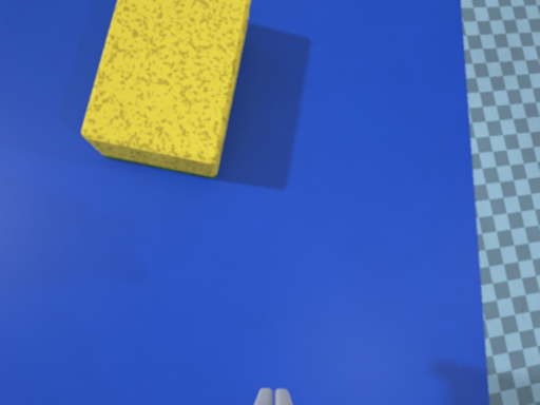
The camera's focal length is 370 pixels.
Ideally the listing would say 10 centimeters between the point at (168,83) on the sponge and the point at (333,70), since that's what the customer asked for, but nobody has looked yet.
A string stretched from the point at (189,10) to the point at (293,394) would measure 21.8 centimeters.
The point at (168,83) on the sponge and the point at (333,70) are 11.4 centimeters apart.
